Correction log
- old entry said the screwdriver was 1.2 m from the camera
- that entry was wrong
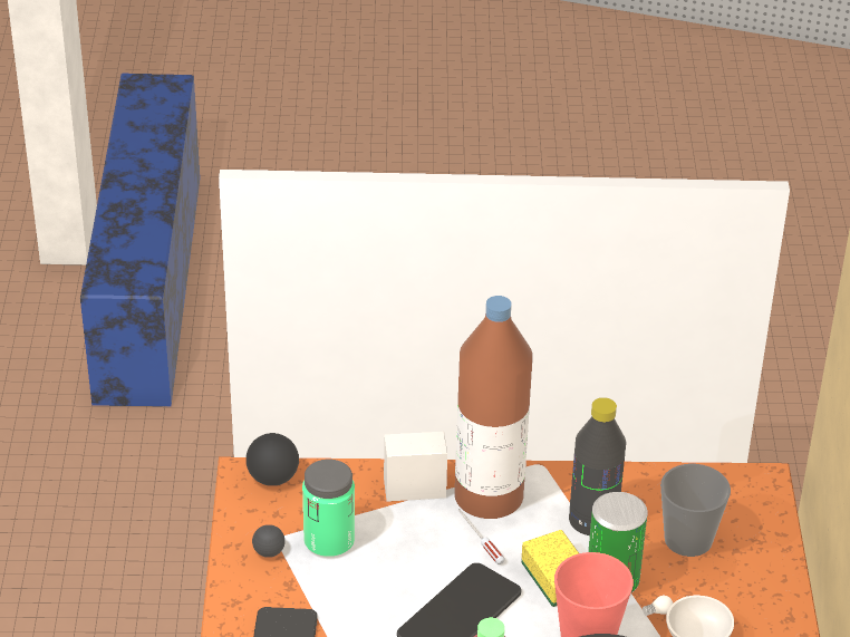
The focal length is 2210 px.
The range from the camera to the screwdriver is 2.7 m.
